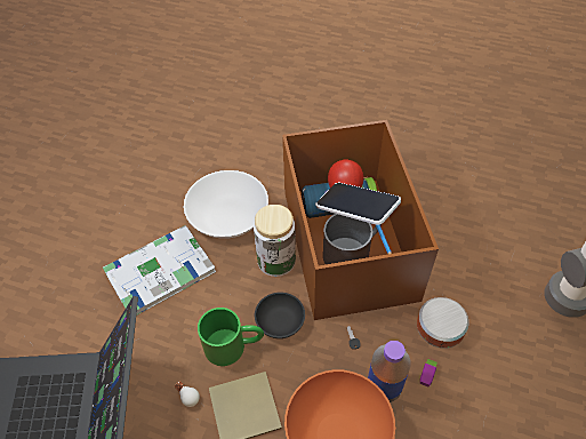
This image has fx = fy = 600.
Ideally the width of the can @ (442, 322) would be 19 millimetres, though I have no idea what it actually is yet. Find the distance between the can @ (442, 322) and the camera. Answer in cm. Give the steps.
Physical span ≈ 8.2 cm
Opposite edges: (419, 311), (464, 333)
Span in the image = √((464 - 419)² + (333 - 311)²) = 50 px
Depth = focal length · physical span / span in the image = 600 · 8.2 / 50 = 98.4 cm
